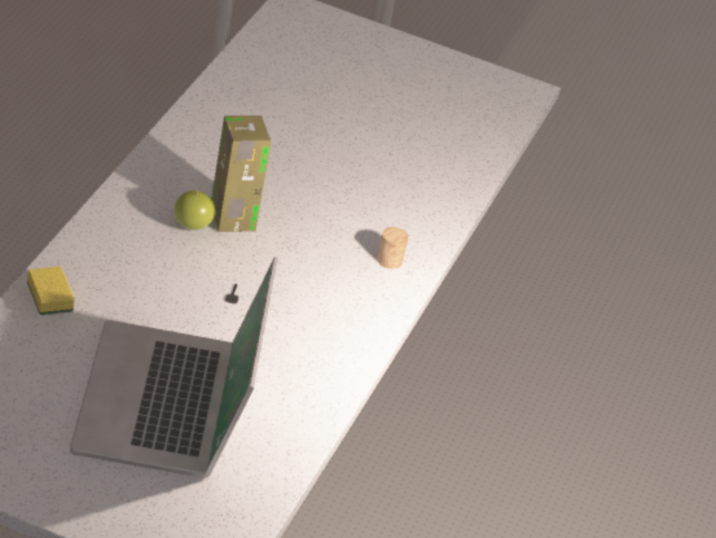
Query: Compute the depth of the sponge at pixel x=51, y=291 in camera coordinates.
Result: 3.94 m
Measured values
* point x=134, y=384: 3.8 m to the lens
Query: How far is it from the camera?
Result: 3.8 m
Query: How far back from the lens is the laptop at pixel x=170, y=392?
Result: 3.8 m
